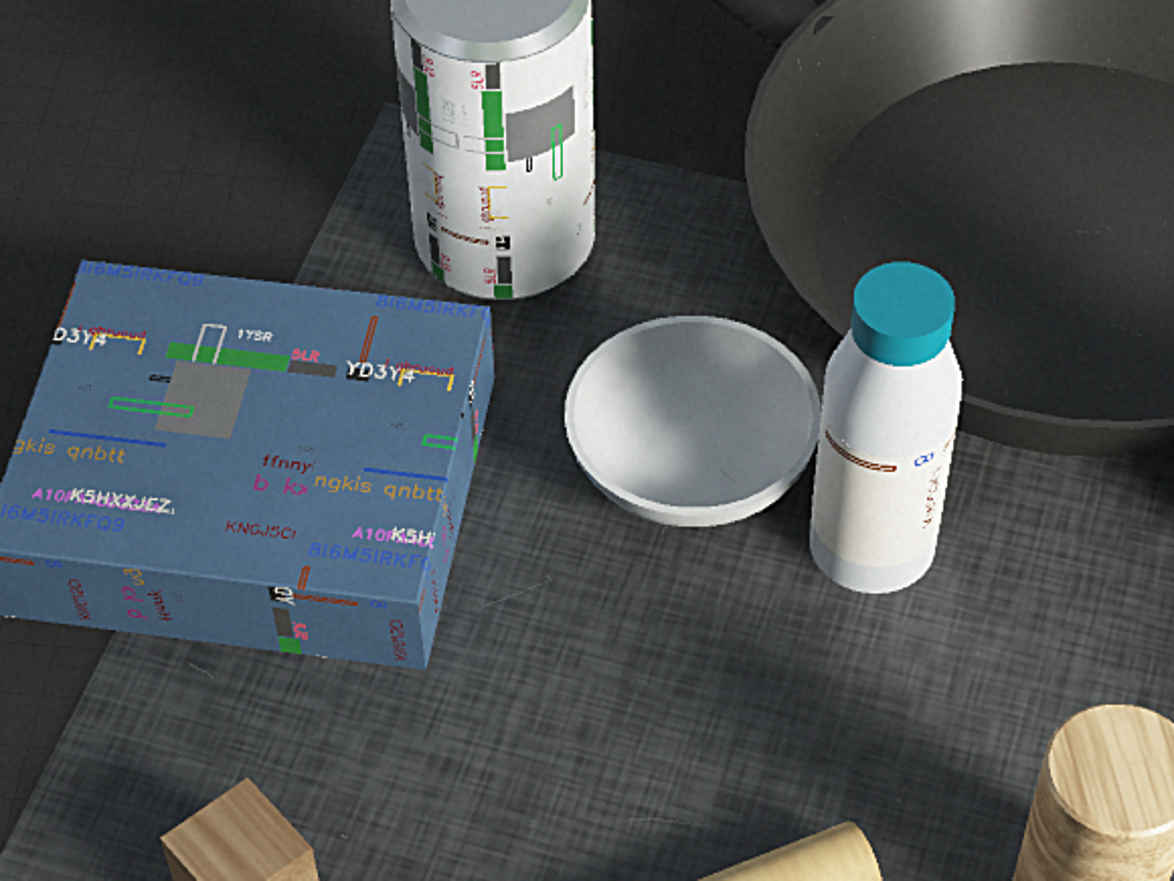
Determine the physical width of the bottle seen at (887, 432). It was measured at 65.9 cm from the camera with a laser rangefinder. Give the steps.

Depth = 65.9 cm (from the question)
Endpoints: (821, 417), (953, 437)
Span in the image = √((953 − 821)² + (437 − 417)²) = 134 px
Focal length ≈ 2580 px
Real span = depth × span in the image ÷ focal length = 65.9 × 134 ÷ 2580 = 3.4 cm
